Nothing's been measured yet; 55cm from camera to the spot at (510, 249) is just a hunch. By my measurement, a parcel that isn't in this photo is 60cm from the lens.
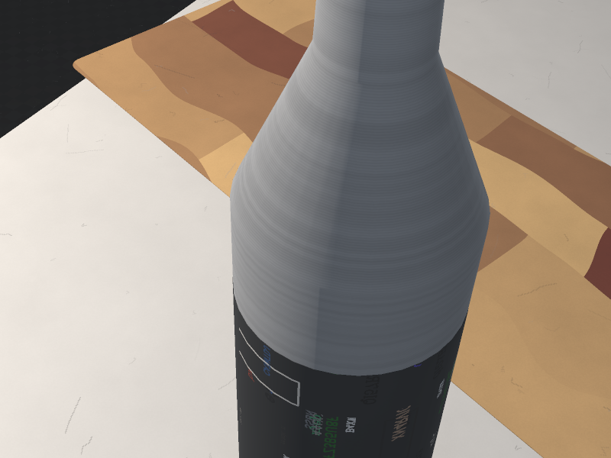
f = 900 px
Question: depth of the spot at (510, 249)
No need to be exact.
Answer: 51cm

